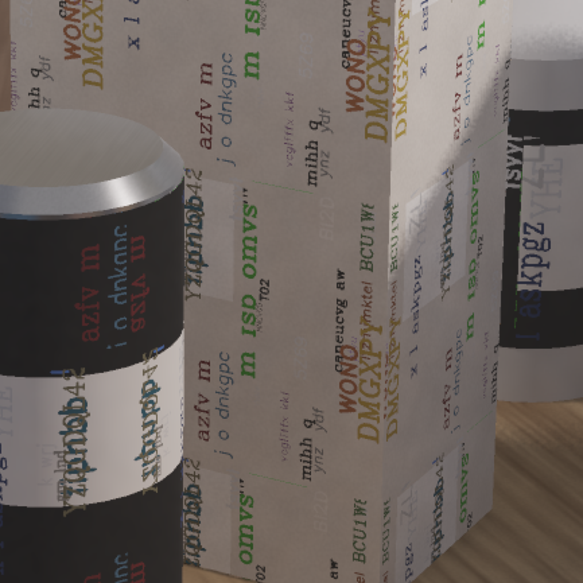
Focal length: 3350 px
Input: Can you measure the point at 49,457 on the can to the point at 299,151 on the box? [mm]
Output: About 116 mm.
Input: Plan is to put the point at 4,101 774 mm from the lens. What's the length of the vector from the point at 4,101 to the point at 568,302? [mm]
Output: About 290 mm.
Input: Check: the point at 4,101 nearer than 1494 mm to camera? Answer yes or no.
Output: Yes.
